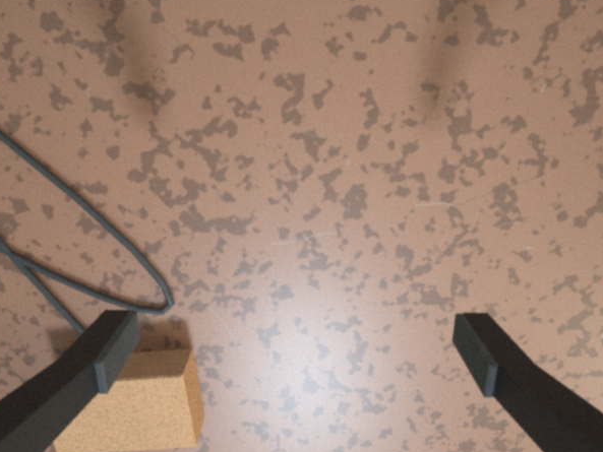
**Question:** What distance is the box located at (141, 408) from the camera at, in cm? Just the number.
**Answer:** 21.3

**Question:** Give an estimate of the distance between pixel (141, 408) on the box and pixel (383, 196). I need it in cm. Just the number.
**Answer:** 15.1

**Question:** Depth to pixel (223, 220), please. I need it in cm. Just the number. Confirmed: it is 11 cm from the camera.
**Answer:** 11

